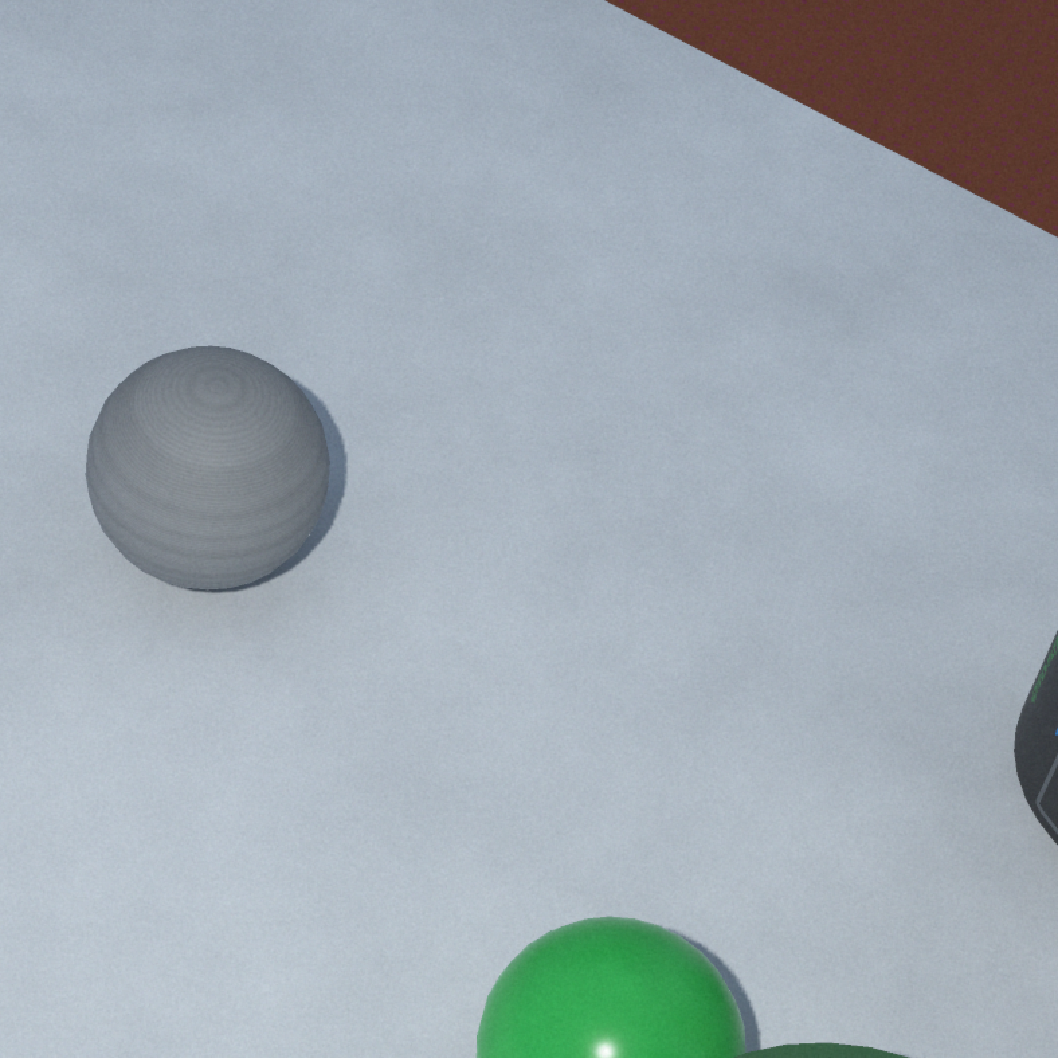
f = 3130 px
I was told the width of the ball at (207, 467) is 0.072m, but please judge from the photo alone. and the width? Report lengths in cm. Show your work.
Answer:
Distance ≈ 65.7 cm
Edge pixels: (86, 467), (329, 467)
Span in the image = 329 − 86 = 243 px
True span = distance × span in the image / focal length = 65.7 × 243 / 3130 = 5.1 cm
